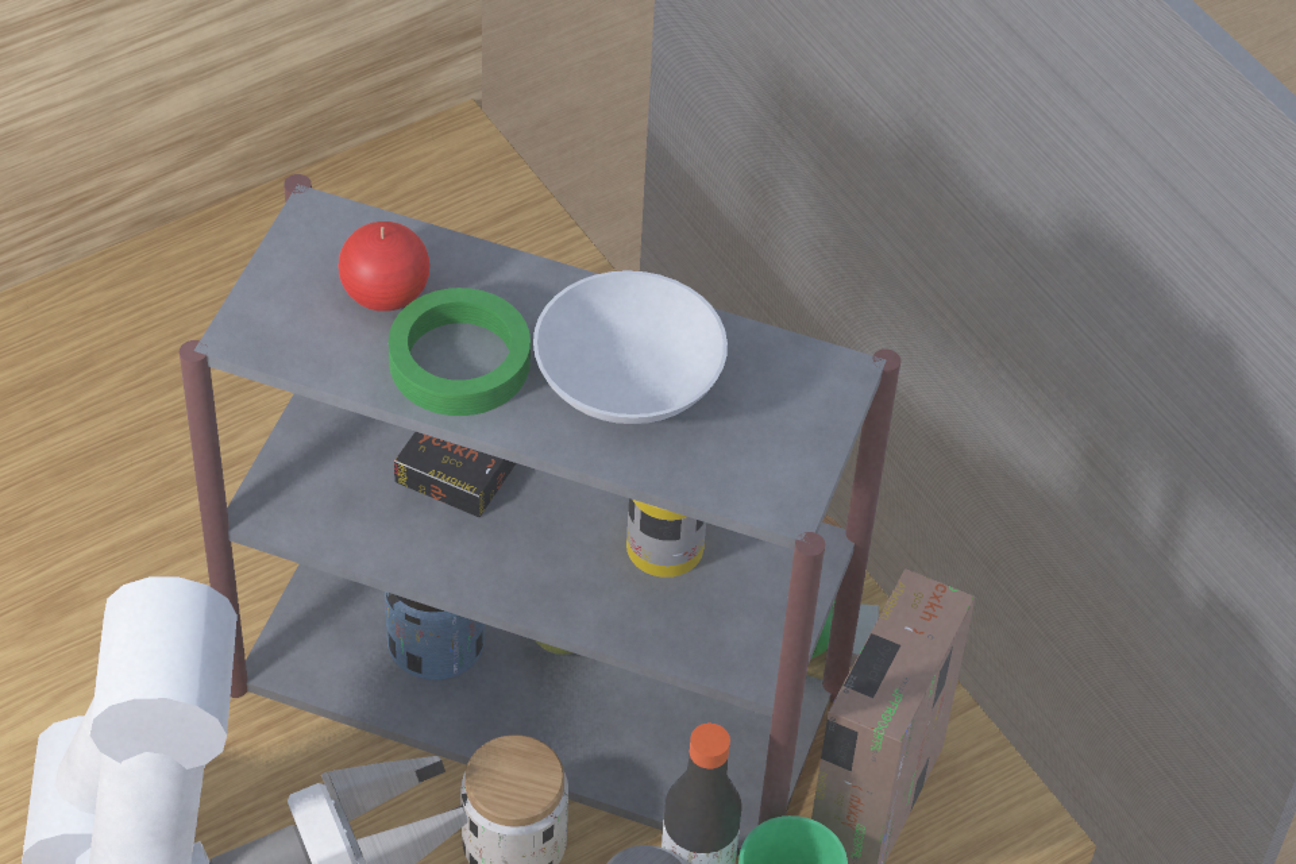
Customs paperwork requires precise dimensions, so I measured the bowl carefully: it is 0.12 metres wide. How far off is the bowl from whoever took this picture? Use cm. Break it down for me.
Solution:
True size: about 12.0 cm (as stated)
Opposite edges: (533, 347), (726, 347)
Size in the image = 726 - 533 = 193 px
Focal length: about 2880 px
Distance = focal length * true size / size in the image = 2880 * 12.0 / 193 = 179.1 cm
